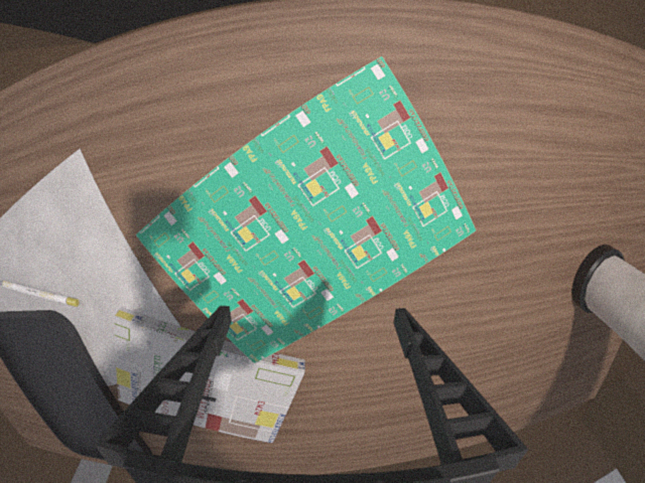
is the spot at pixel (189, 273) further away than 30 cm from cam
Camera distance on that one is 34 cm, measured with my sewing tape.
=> Yes.
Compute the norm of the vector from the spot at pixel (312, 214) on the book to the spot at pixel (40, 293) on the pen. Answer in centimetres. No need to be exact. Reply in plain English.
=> It comes to 42 cm.
